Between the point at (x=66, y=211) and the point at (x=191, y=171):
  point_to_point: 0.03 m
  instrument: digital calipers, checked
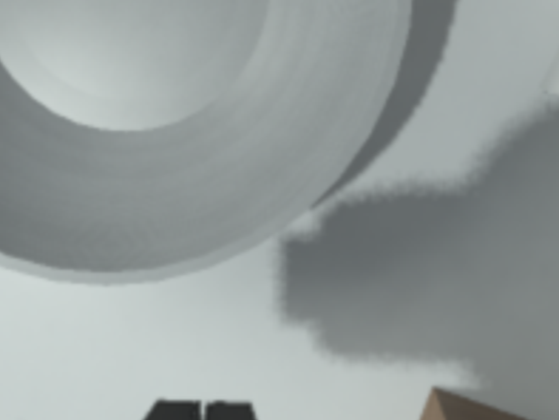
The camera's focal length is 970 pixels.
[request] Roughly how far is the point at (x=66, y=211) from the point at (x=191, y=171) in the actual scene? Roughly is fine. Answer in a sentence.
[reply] Between the point at (x=66, y=211) and the point at (x=191, y=171), the distance is 0.03 m.
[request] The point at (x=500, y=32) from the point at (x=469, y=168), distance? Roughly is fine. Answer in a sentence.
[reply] Taking depth into account, the point at (x=500, y=32) and the point at (x=469, y=168) are 0.03 m apart.
